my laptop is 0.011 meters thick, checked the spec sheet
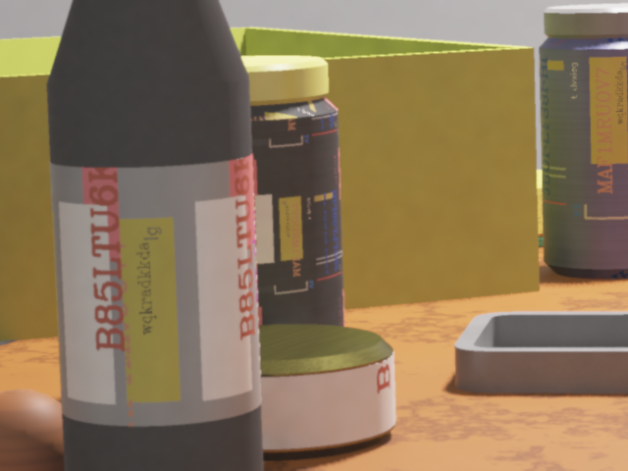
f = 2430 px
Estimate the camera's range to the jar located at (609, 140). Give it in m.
1.215
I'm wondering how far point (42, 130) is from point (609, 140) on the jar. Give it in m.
0.295
